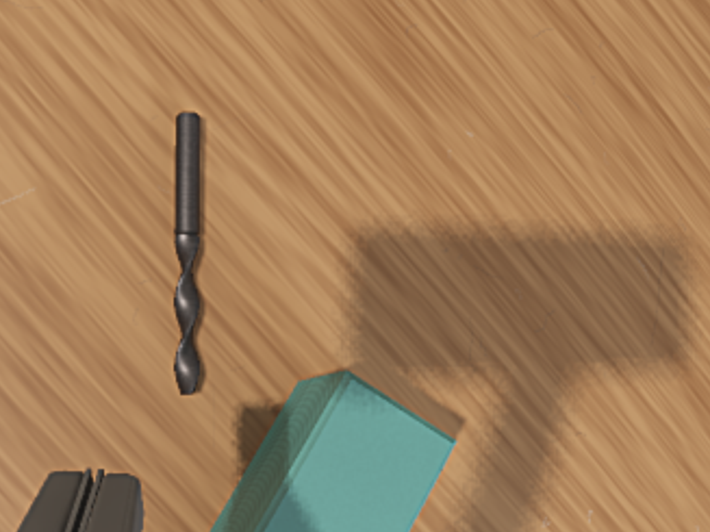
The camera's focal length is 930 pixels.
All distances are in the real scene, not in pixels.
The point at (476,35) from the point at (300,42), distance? 1.8 inches
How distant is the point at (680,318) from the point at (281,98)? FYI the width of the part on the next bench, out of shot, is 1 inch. 4.5 inches
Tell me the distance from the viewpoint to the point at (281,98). 8 inches
